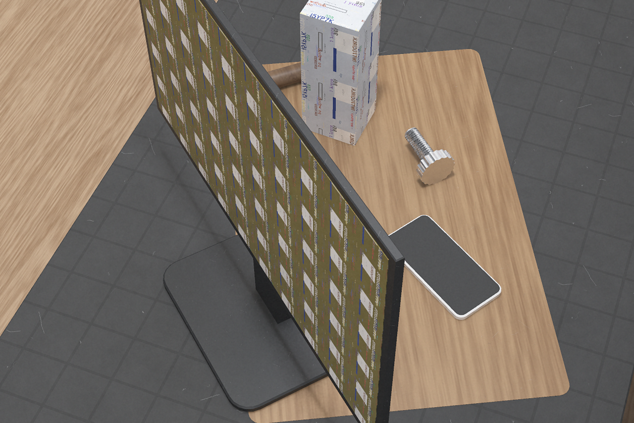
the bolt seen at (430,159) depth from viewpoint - 1371 millimeters
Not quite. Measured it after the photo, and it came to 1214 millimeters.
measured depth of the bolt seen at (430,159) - 1214 millimeters
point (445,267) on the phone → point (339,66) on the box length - 242 millimeters
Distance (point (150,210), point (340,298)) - 421 millimeters
